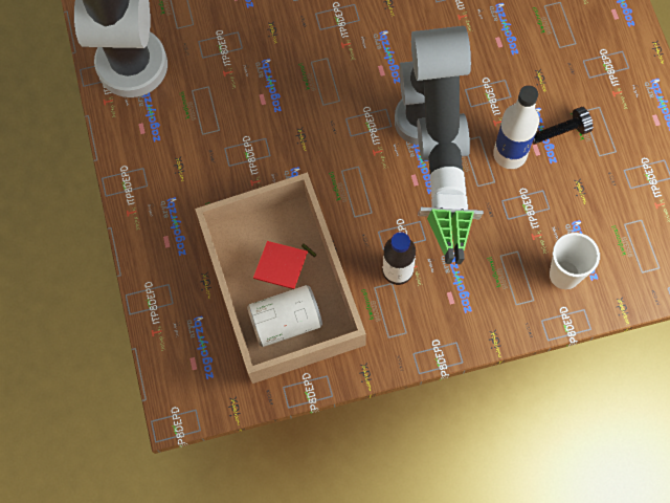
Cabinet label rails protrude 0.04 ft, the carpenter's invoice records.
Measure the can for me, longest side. 0.4 ft
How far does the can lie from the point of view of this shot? 5.9 ft
